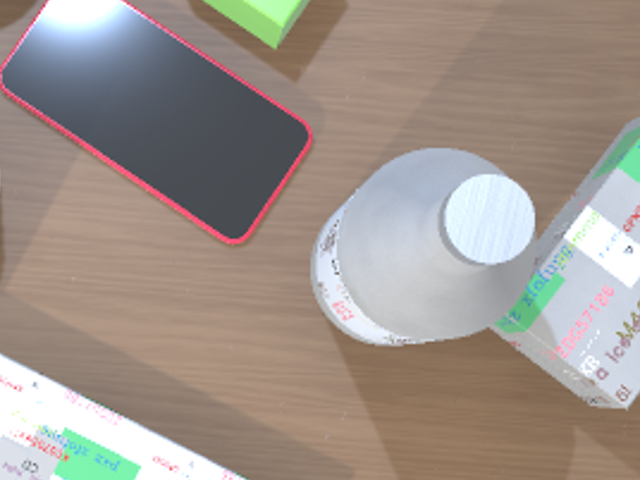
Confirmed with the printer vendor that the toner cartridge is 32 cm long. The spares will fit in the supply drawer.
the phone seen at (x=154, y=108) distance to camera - 90 cm
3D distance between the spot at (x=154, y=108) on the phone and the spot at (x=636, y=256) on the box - 24 cm
